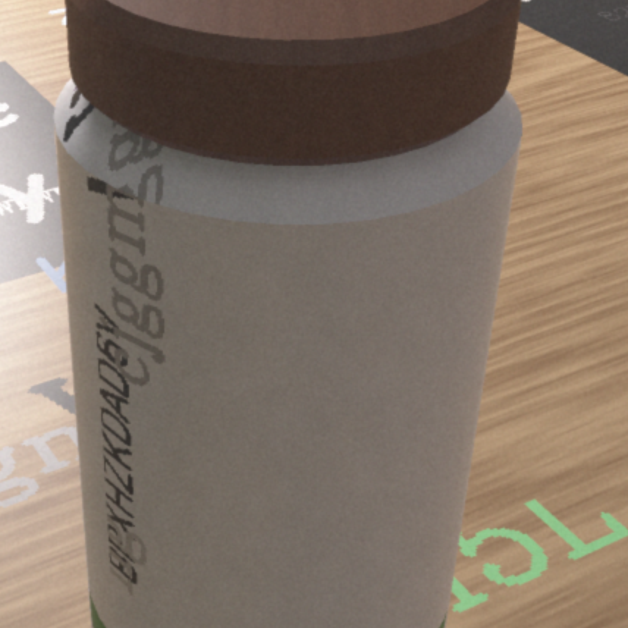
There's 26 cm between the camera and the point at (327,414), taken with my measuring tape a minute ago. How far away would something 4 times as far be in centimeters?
104
